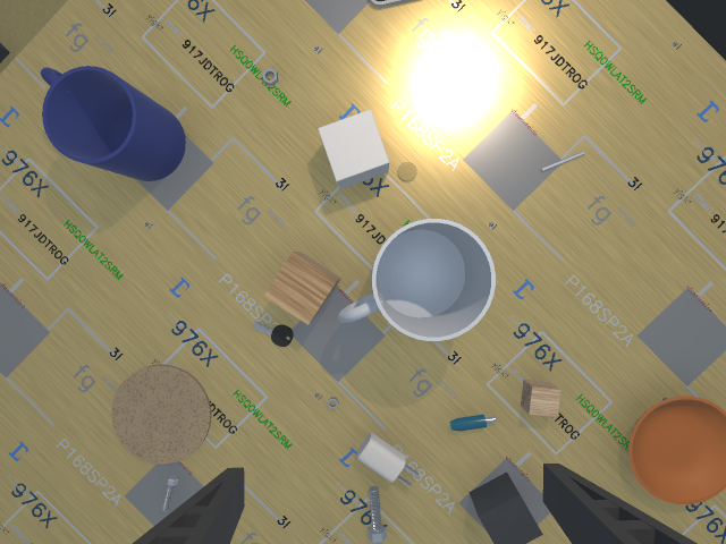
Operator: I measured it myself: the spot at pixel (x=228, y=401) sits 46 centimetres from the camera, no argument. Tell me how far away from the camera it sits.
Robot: 46 centimetres
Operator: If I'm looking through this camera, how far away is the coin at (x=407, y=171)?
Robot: 44.3 centimetres
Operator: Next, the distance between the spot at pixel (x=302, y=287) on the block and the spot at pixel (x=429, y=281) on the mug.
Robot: 12.2 centimetres
